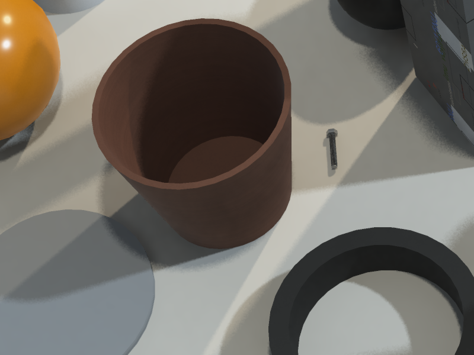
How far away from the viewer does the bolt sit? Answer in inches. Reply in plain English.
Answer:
The z-distance from the camera to the bolt is 32.6 inches.
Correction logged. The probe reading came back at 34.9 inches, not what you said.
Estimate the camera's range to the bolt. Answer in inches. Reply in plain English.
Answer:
The distance between the lens and the bolt is 34.9 inches.
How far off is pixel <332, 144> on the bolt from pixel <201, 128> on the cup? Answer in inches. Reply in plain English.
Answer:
The distance from pixel <201, 128> on the cup to pixel <332, 144> on the bolt is 2.7 inches.
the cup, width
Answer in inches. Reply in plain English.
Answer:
For the cup, the width is 3.6 inches.
